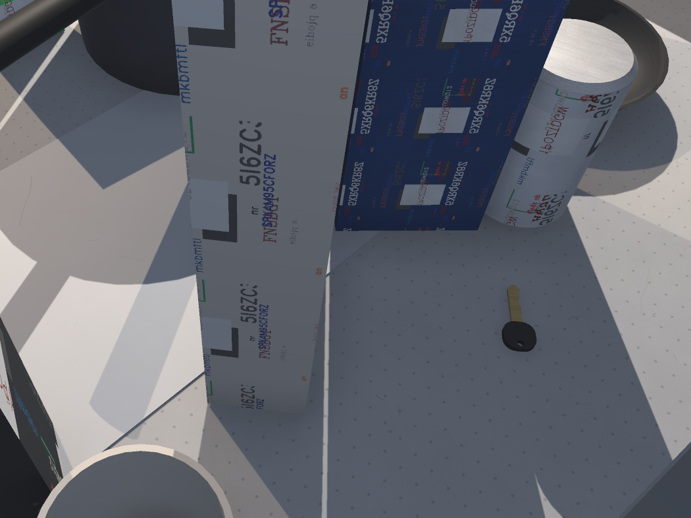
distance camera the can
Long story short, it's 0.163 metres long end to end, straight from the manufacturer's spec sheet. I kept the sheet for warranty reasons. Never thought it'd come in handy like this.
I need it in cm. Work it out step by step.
Actual size = 16.3 cm (from the question)
Edges: (526, 227), (606, 28)
Apparent size = √((606 - 526)² + (227 - 28)²) = 214 px
Focal length ≈ 730 px
Depth = focal length × actual size / apparent size = 730 × 16.3 / 214 = 55.6 cm
